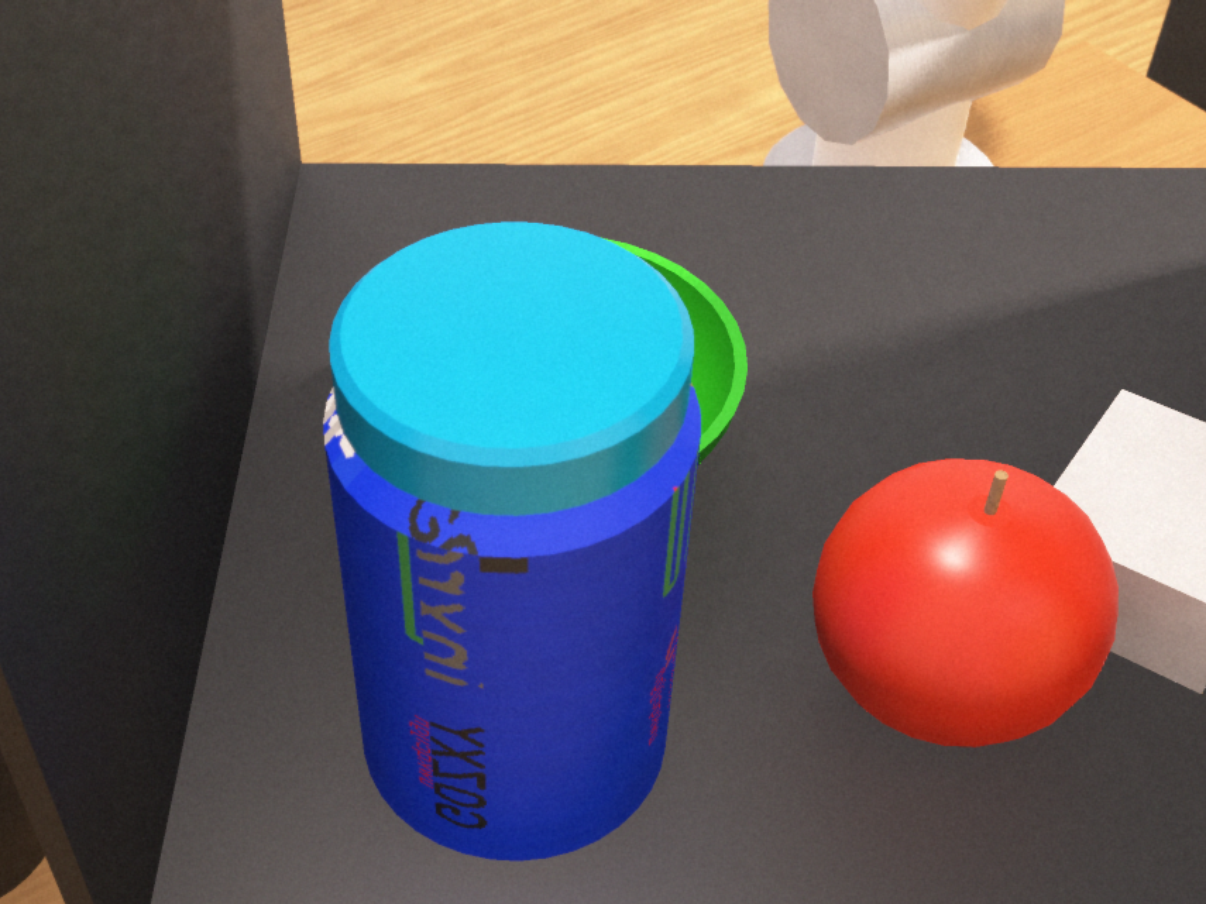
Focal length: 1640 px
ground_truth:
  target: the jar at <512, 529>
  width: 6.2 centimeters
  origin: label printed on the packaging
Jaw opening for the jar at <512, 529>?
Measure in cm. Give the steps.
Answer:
Actual size ≈ 6.2 cm (given)
There's nothing to calculate: the width is 6.2 cm.
